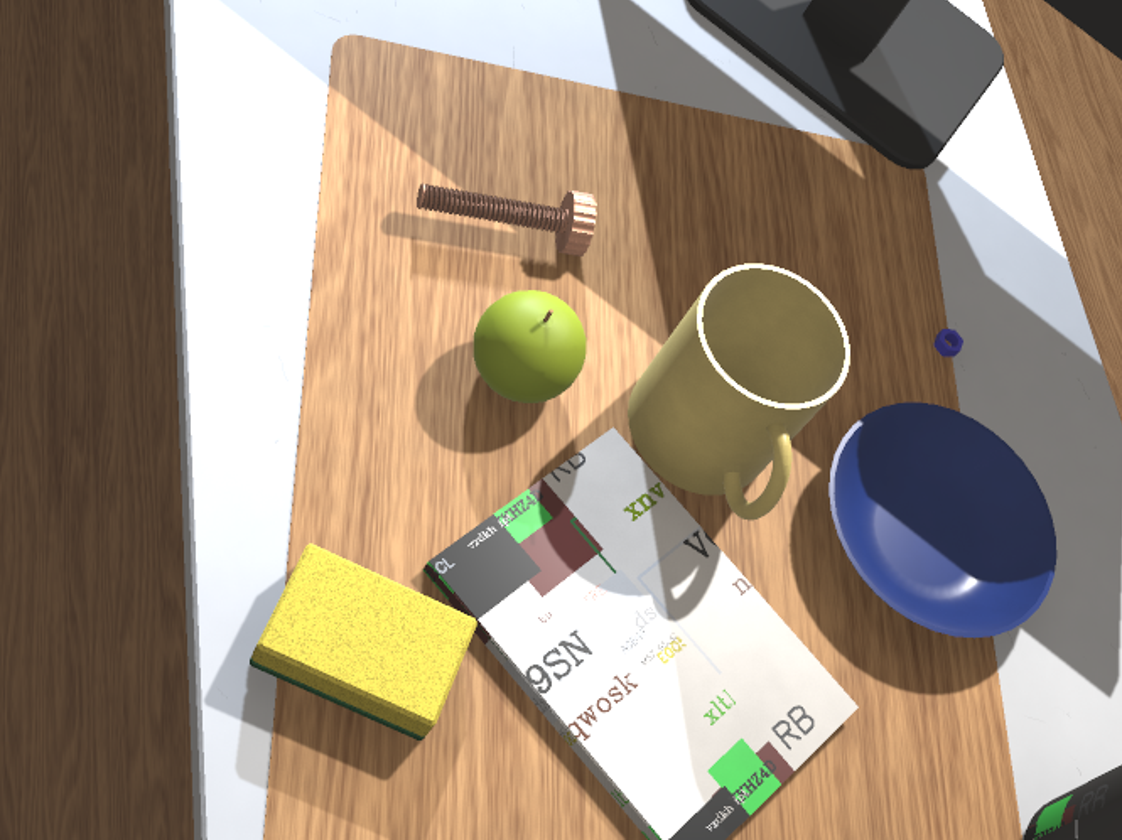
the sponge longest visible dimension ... 9.4 cm
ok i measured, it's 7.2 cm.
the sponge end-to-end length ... 7.2 cm
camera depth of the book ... 68.3 cm
